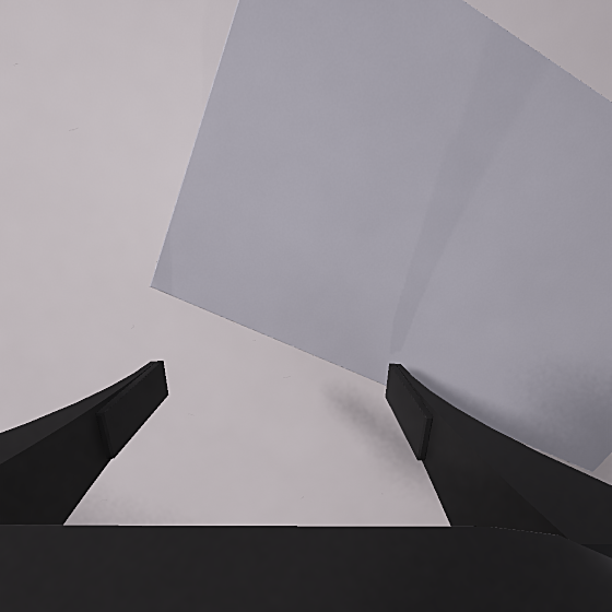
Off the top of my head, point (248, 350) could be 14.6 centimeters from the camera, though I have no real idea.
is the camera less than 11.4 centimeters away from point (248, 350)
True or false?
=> false
